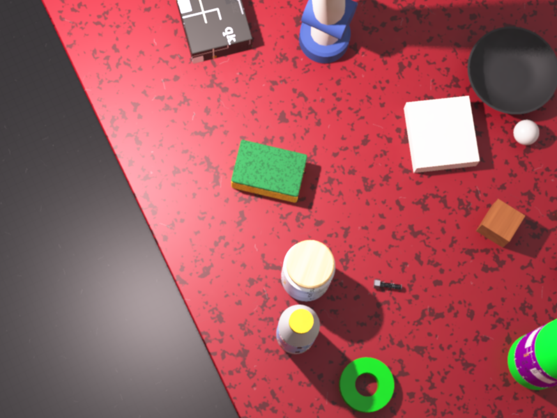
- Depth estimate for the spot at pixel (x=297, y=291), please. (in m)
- 1.57 meters
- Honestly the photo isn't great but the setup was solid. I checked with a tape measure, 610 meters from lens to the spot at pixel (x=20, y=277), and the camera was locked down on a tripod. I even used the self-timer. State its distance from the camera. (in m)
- That 610 meters doesn't fit this picture. I'd estimate 2.31 meters.
